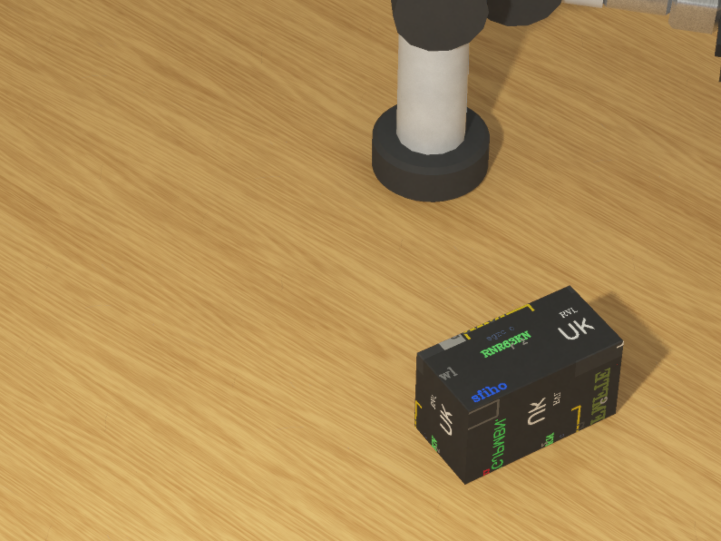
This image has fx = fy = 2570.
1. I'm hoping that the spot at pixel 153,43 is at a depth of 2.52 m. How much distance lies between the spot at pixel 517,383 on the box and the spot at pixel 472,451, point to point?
Approx. 0.06 m
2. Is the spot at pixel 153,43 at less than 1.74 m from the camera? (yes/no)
No
